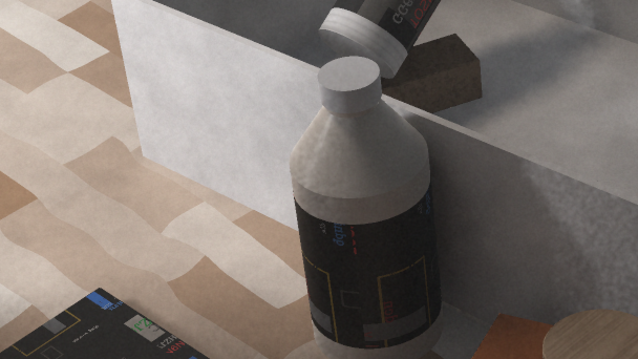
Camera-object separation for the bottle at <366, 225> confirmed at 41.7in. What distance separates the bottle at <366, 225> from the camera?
41.7in
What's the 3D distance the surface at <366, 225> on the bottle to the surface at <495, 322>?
Roughly 3.6in
